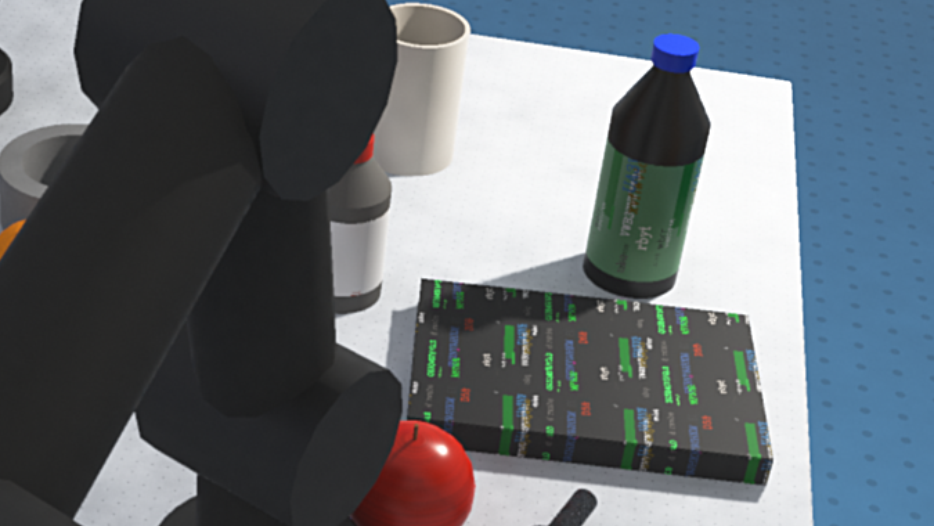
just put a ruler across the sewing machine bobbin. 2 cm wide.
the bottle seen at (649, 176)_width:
6.5 cm
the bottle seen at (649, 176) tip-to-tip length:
19 cm
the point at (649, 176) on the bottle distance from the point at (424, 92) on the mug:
20.9 cm
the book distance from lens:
112.1 cm
